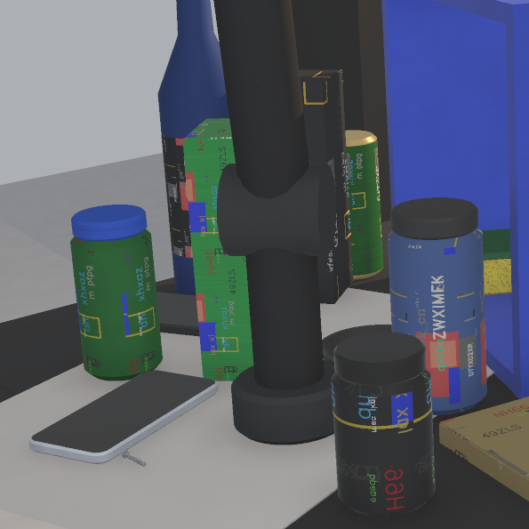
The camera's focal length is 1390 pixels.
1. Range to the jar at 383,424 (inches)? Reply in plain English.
Around 32.6 in.
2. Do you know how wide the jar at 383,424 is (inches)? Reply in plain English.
2.3 in, roughly.
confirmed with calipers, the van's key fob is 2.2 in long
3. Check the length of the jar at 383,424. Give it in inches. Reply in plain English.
4.4 in or so.
